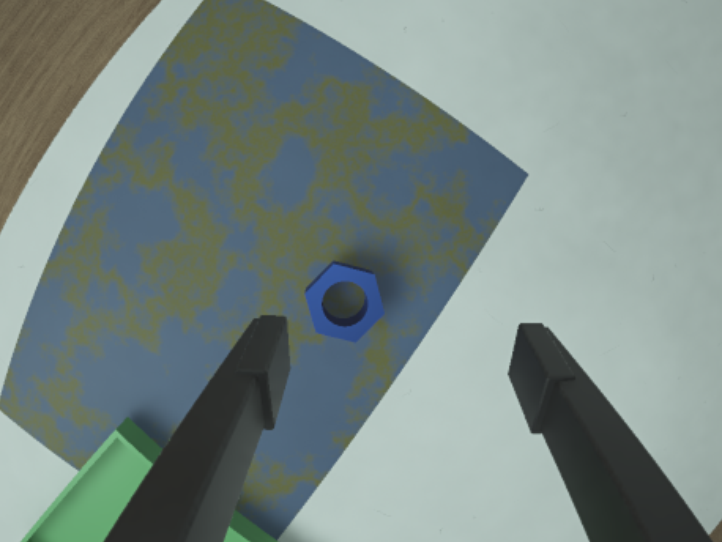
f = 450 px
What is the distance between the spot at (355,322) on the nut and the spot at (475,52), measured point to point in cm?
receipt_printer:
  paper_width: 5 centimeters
Estimated: 17.8 centimeters.
